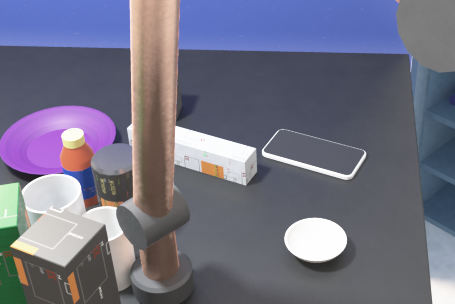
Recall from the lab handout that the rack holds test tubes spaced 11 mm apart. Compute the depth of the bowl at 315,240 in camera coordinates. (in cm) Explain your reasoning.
True size ≈ 8.0 cm
Edge pixels: (284, 240), (346, 240)
Size in the image = 346 - 284 = 62 px
Focal length ≈ 780 px
Depth = focal length × true size / size in the image = 780 × 8.0 / 62 = 100.6 cm
